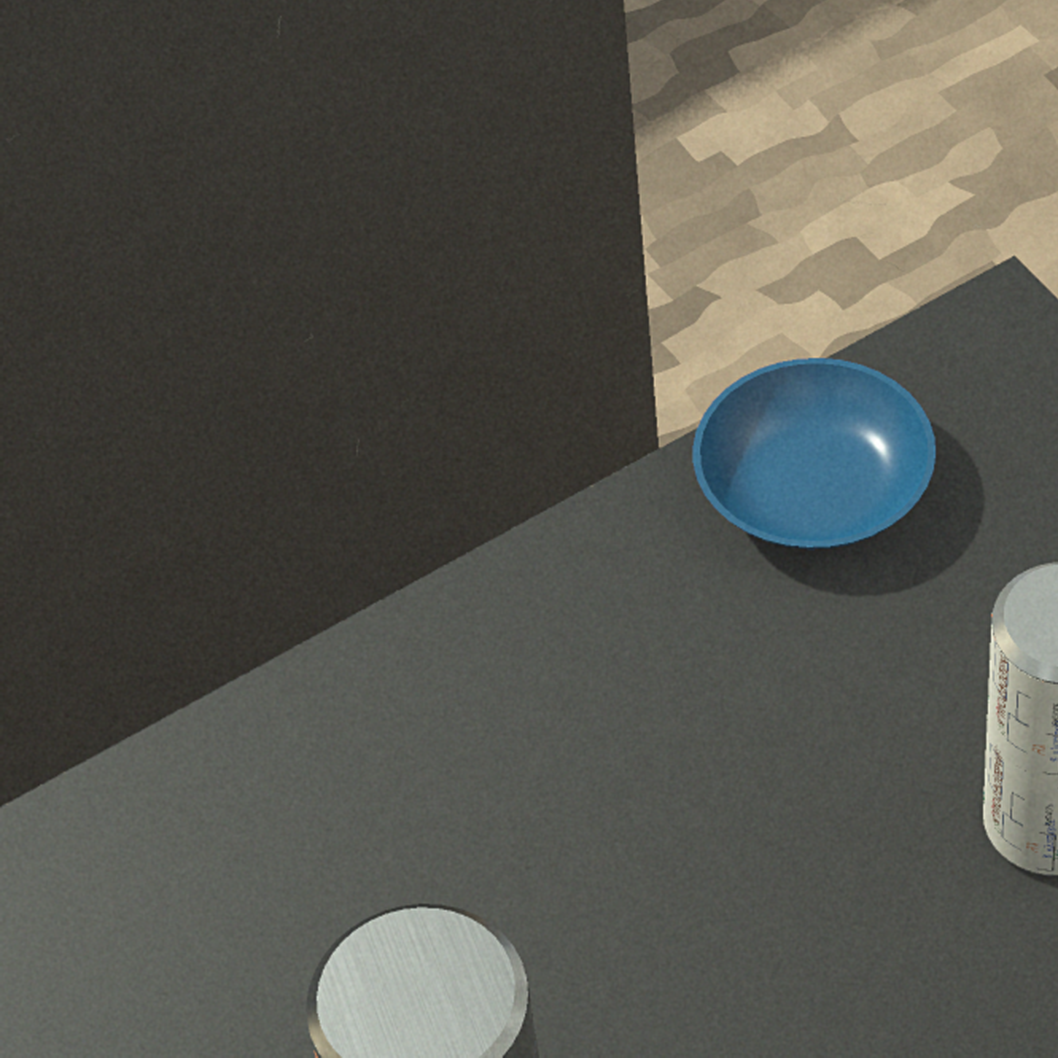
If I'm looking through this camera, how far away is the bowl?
1.42 meters
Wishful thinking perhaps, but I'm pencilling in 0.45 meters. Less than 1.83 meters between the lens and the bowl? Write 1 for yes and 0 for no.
1
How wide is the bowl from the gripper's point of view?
0.1 meters
